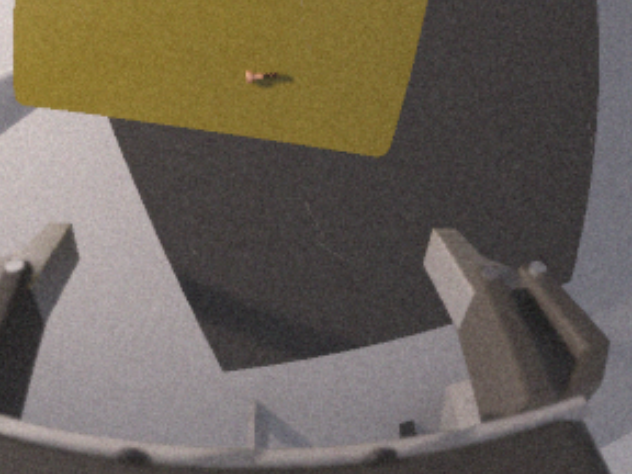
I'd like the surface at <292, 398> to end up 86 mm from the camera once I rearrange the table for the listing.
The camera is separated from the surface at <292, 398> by 1923 mm.
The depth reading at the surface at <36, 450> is 43 mm.
